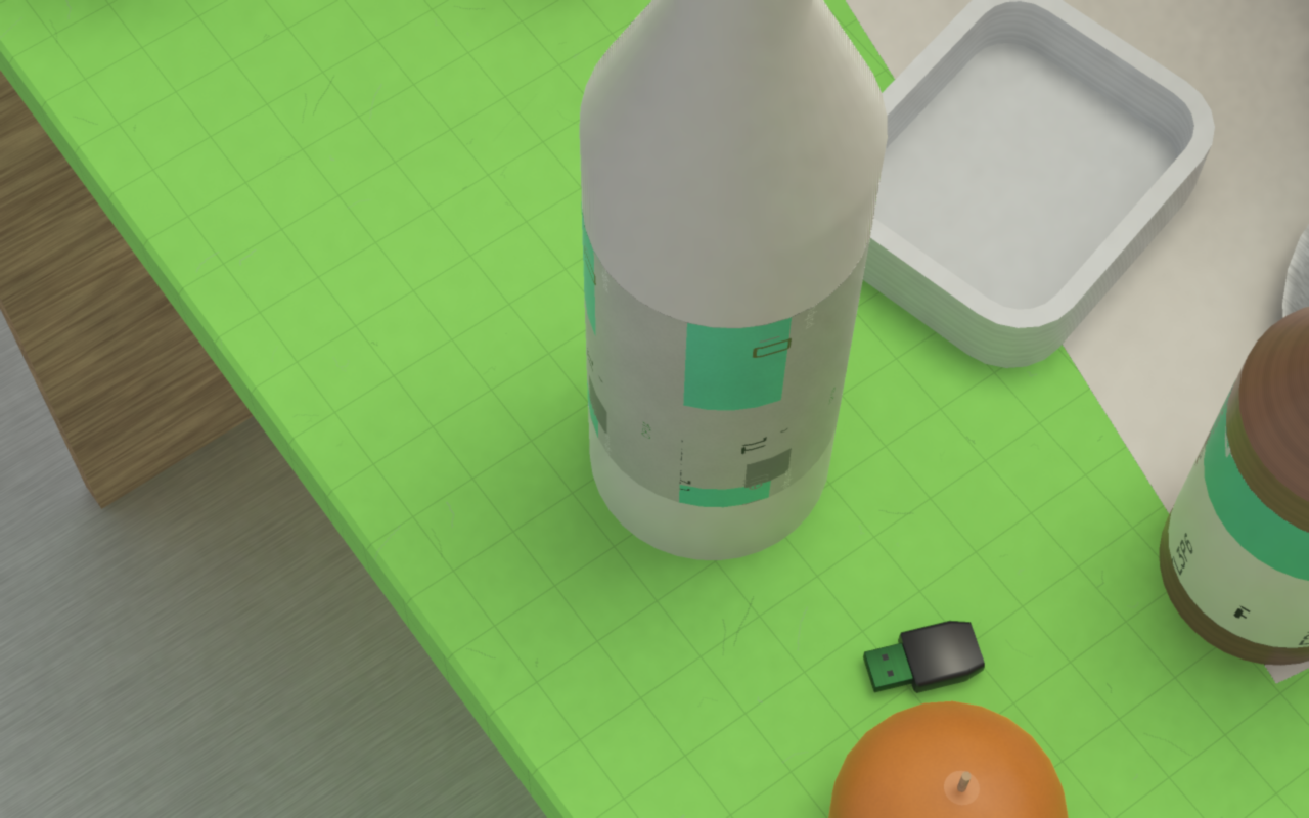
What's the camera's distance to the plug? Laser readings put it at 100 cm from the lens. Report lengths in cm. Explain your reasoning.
Distance from the camera: about 100.0 cm (your figure)
Answer: 100.0 cm
